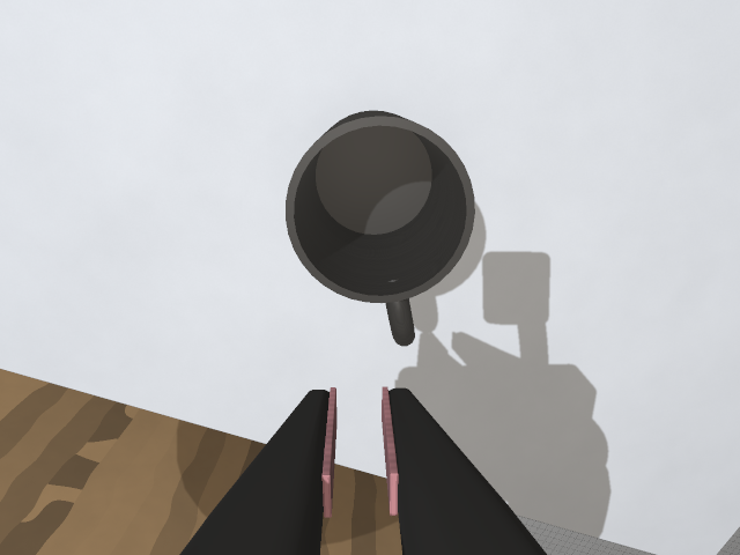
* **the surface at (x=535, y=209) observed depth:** 10.3 inches
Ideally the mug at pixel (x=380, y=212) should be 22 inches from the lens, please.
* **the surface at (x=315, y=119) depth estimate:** 9.6 inches
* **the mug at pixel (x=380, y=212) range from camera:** 10.1 inches
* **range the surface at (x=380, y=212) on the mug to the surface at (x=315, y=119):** 2.3 inches
